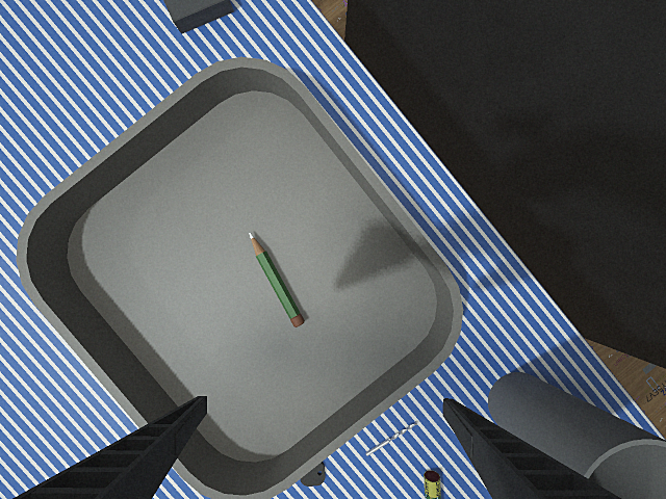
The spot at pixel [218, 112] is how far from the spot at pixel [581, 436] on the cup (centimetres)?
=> Roughly 34.9 centimeters
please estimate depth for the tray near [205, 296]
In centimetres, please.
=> Roughly 26.4 centimeters
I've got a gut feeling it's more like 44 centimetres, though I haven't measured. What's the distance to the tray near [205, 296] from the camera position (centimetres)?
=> Roughly 26.4 centimeters
